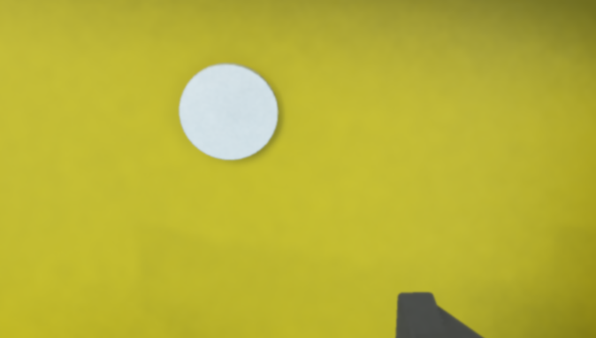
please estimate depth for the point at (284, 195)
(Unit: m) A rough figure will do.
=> 0.16
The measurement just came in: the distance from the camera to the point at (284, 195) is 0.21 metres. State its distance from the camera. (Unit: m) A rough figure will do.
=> 0.21
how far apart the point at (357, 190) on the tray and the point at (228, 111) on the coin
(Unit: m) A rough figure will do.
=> 0.04
